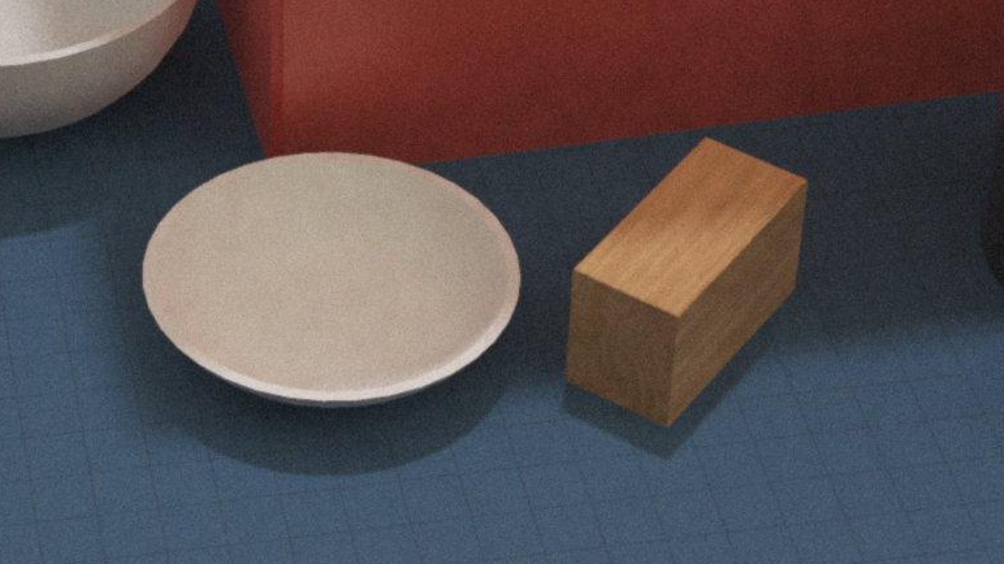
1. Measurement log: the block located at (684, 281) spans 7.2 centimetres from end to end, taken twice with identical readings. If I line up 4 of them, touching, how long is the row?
28.8 centimetres
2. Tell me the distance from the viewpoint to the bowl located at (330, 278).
About 85.6 centimetres
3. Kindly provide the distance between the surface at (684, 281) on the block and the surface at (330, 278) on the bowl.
About 9.5 centimetres
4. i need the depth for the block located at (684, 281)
About 80.6 centimetres
